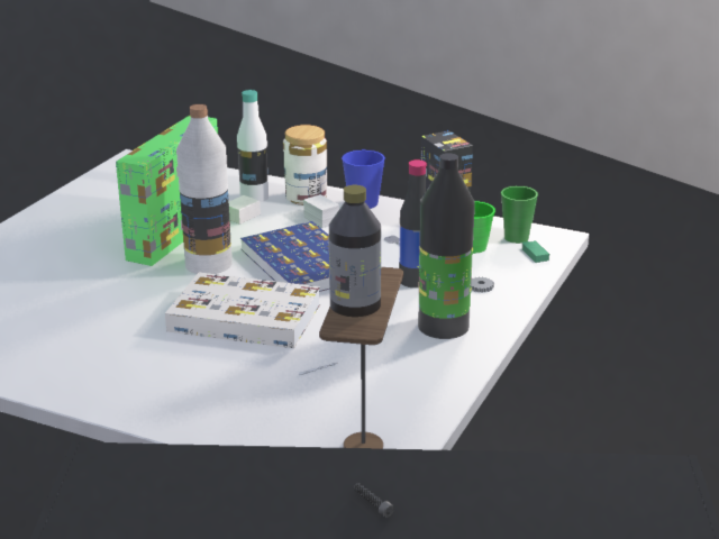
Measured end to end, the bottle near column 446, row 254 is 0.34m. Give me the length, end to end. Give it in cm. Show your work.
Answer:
Physical span ≈ 34.0 cm (from the question)
So the length is 34.0 cm.
